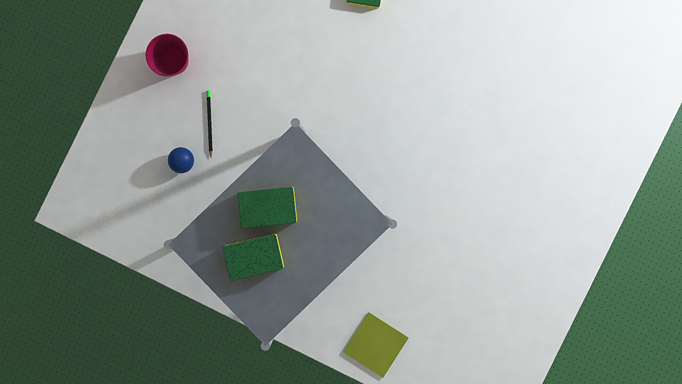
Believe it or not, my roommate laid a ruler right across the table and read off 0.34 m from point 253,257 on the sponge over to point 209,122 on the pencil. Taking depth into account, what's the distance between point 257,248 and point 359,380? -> around 0.38 m
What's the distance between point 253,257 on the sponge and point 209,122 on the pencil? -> 0.34 m
